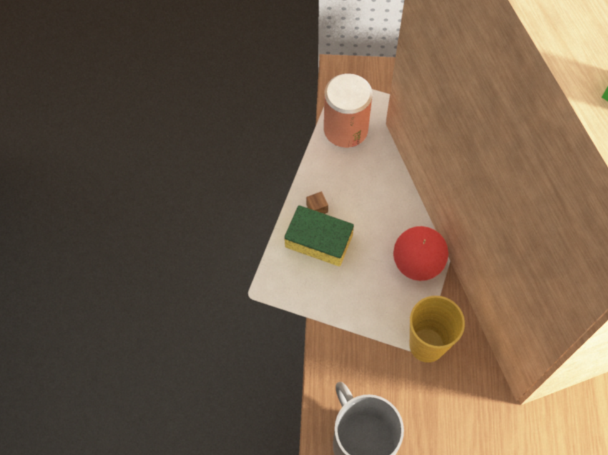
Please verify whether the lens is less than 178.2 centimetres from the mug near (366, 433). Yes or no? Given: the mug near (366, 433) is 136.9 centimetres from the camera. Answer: Yes.
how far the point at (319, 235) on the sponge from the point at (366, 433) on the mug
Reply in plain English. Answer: I get 36.2 centimetres.
